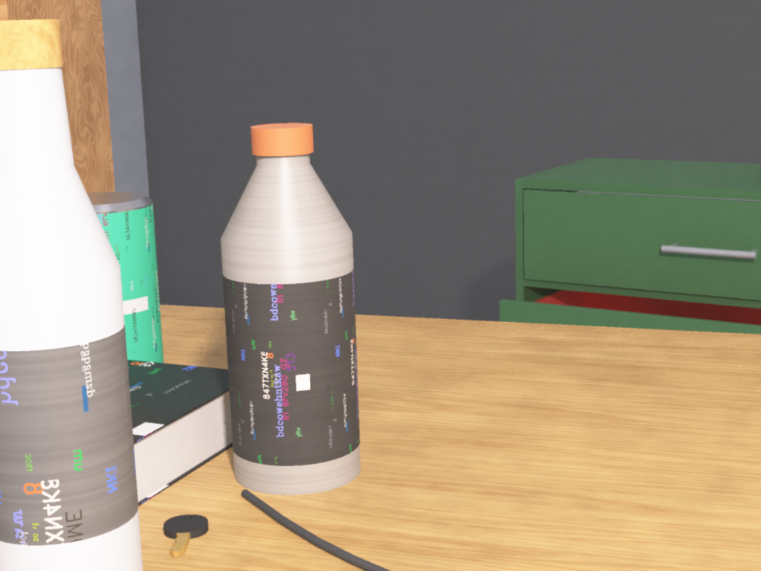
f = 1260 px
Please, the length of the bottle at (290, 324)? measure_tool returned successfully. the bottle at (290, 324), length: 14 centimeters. 14 centimeters.
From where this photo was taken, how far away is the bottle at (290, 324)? 46.7 centimeters.
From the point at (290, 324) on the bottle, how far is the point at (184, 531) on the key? 8.4 centimeters.
